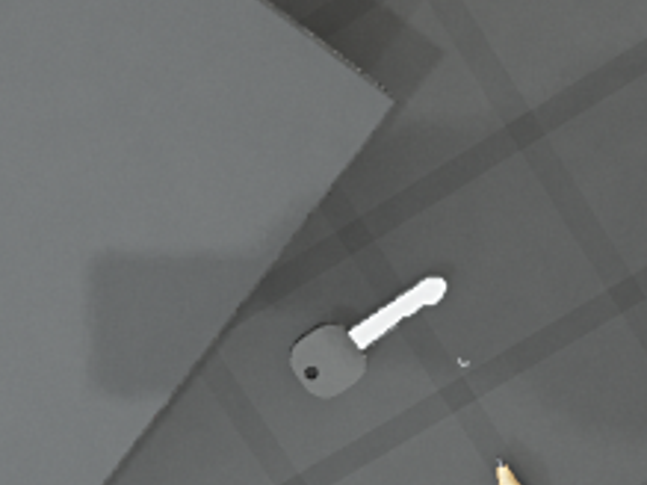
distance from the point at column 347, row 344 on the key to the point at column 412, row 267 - 28 mm
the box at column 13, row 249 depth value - 243 mm
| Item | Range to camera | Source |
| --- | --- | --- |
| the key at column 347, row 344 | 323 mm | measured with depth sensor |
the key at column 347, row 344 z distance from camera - 323 mm
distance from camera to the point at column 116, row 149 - 242 mm
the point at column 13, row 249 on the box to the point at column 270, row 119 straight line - 63 mm
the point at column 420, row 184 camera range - 318 mm
